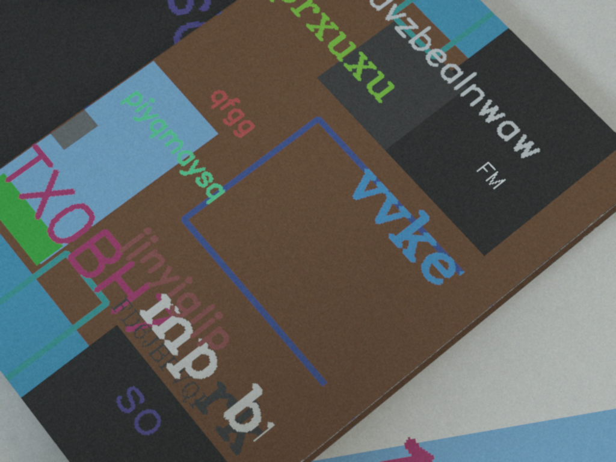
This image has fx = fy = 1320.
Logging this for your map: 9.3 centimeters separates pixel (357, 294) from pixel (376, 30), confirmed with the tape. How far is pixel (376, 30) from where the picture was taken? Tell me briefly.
43.7 centimeters from the camera.
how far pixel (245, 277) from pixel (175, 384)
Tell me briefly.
3.9 centimeters
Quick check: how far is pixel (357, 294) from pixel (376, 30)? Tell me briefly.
Straight line: 9.3 centimeters.
